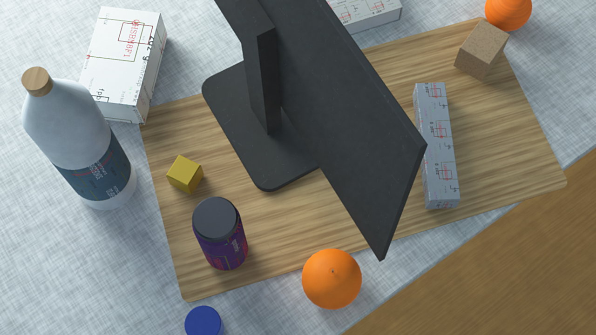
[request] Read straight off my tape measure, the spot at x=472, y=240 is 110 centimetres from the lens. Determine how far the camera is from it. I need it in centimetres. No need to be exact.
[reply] 110 centimetres
